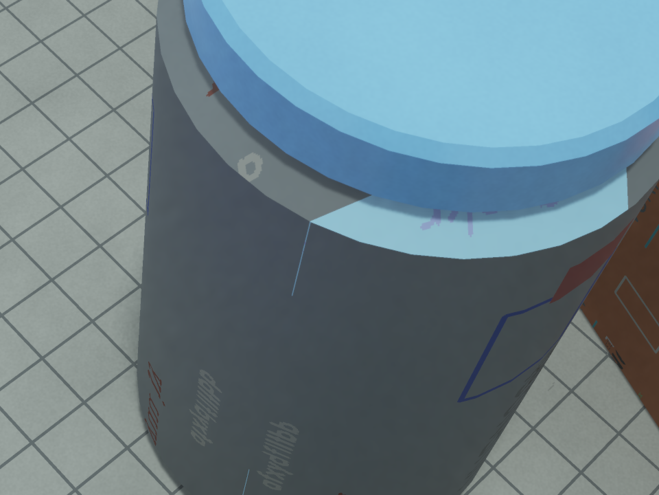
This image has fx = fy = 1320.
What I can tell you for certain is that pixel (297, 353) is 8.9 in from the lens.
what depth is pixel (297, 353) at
8.9 in
